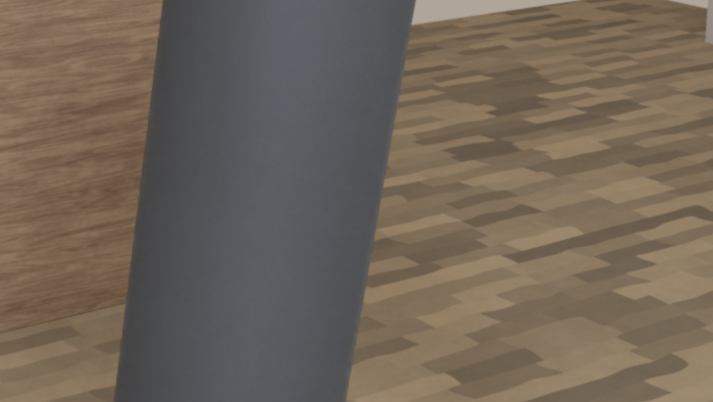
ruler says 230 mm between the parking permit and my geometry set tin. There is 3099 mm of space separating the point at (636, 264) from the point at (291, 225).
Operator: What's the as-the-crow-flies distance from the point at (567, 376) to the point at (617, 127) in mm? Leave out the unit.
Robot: 1726
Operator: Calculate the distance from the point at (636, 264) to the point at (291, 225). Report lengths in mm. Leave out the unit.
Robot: 3099
